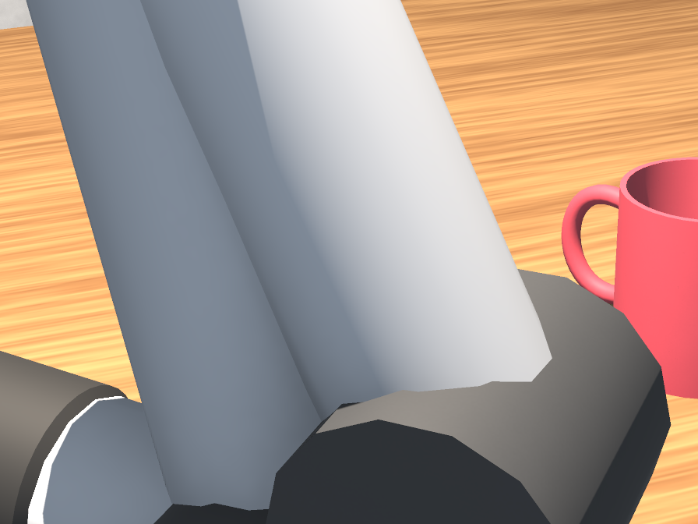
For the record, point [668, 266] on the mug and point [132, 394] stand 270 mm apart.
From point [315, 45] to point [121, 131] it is 51 mm.
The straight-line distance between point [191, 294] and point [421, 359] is 57 mm.
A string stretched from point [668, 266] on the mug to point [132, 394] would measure 270 mm.
